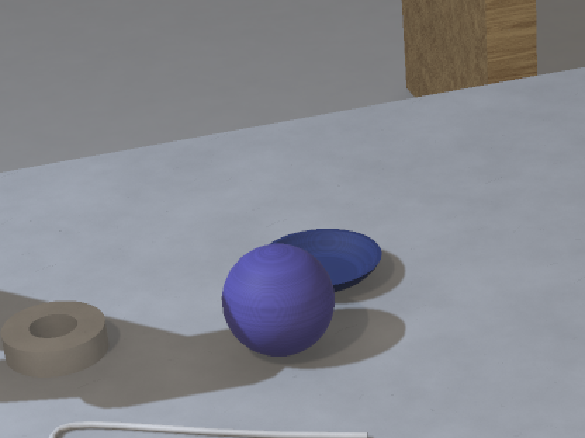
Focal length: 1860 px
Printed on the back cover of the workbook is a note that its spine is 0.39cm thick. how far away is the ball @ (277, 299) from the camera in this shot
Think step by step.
True size ≈ 7.1 cm
Endpoints: (222, 300), (333, 300)
Size in pixels = 333 - 222 = 111 px
Distance = focal length * true size / size in pixels = 1860 * 7.1 / 111 = 119.0 cm
